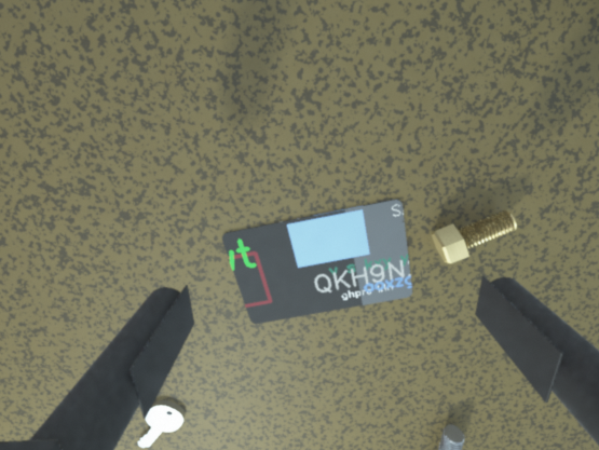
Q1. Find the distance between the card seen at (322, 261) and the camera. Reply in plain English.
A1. I'd say 152 millimeters.

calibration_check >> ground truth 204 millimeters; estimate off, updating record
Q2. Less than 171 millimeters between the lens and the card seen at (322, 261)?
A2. no

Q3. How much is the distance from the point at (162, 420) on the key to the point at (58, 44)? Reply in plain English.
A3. It comes to 268 millimeters.

